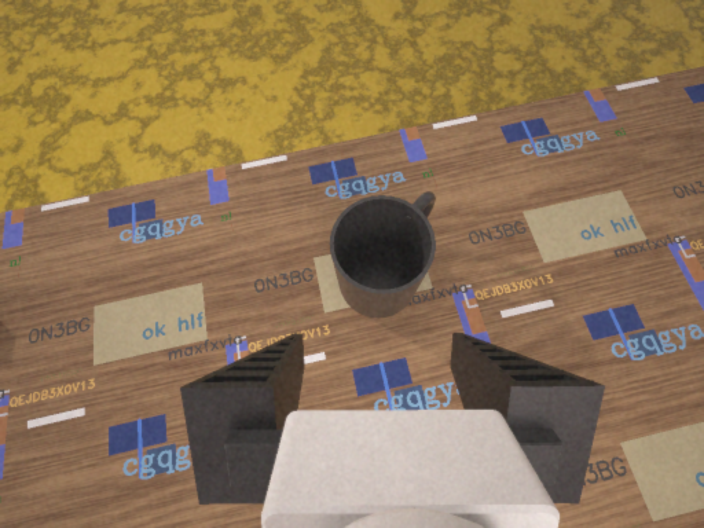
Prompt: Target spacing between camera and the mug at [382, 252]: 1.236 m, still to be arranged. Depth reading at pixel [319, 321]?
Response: The depth of pixel [319, 321] is 0.339 m.

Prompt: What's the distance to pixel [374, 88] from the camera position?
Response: The camera is separated from pixel [374, 88] by 1.555 m.

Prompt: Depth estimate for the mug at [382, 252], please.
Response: The mug at [382, 252] has a depth from the camera of 0.354 m.

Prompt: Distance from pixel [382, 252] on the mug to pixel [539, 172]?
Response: Straight-line distance, pixel [382, 252] on the mug to pixel [539, 172]: 0.194 m.

